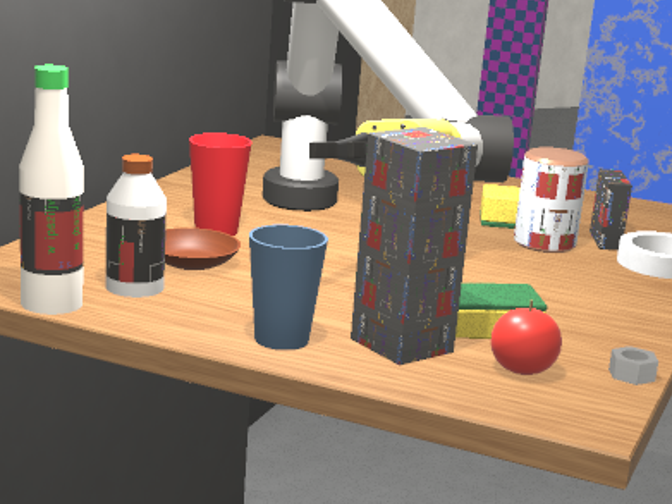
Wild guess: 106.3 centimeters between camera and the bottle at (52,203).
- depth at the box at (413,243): 119.4 centimeters
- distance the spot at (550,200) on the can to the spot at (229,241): 37.7 centimeters
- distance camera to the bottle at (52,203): 125.1 centimeters
